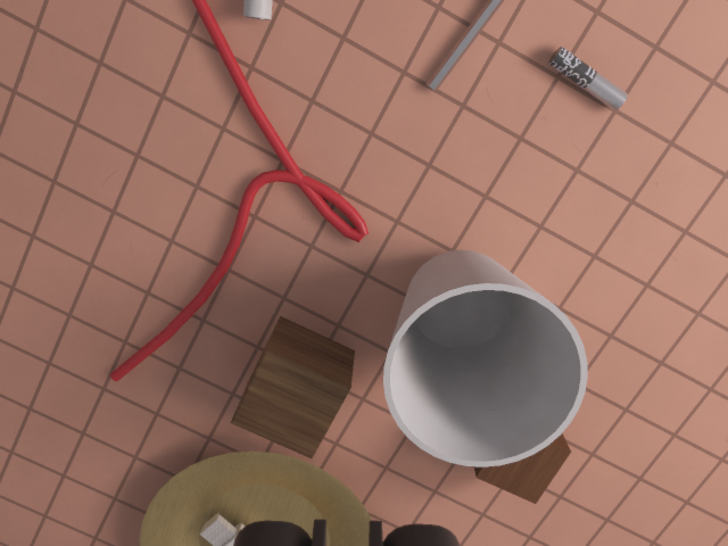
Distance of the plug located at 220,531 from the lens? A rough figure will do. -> ~43 centimeters.
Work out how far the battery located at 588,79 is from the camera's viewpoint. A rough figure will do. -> ~34 centimeters.
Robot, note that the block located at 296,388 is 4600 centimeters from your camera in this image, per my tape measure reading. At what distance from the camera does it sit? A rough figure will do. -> Roughly 35 centimeters. The 4600 centimeters figure must have the wrong number or unit.
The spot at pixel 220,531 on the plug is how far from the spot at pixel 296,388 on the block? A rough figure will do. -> ~14 centimeters.
